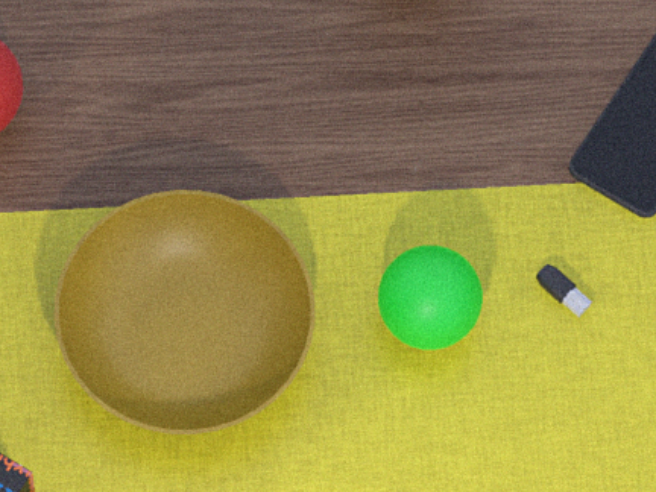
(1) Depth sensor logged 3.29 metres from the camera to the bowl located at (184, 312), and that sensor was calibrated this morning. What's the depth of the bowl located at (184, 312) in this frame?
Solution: 3.29 metres.
